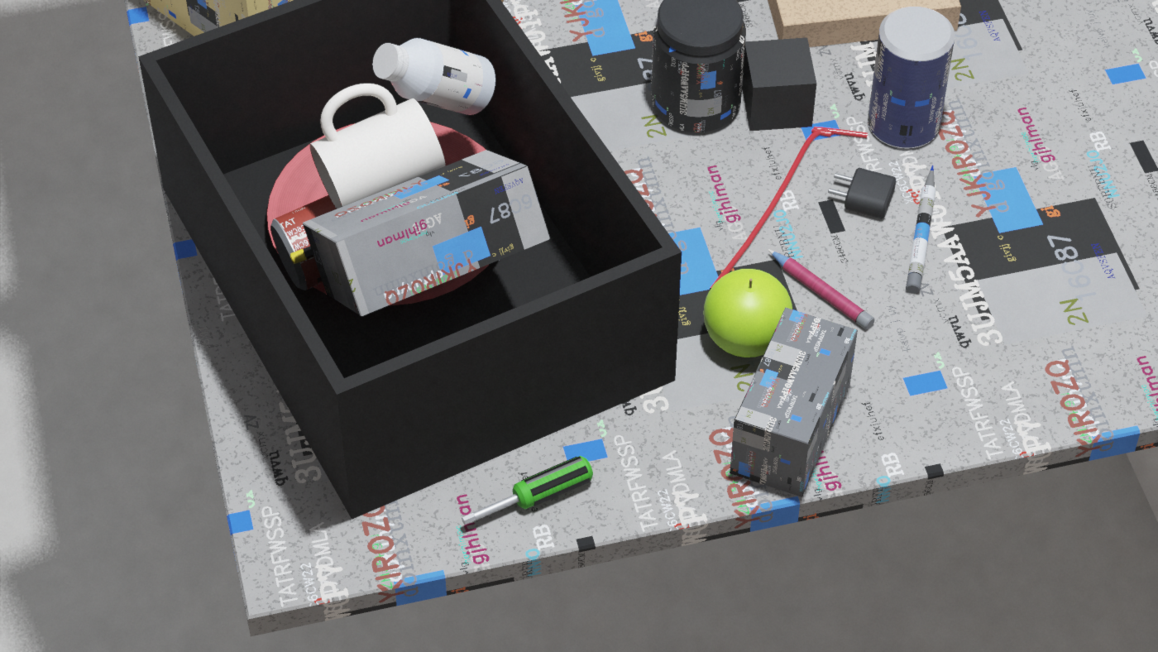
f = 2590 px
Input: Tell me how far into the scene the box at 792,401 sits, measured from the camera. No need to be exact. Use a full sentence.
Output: Measured from the camera, the box at 792,401 is 2.1 metres away.
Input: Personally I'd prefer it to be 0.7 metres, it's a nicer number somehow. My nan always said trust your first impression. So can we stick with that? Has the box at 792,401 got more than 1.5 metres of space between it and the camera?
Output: yes
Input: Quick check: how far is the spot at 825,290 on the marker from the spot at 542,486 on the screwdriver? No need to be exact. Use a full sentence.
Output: A straight line from the spot at 825,290 on the marker to the spot at 542,486 on the screwdriver would be 0.3 metres long.
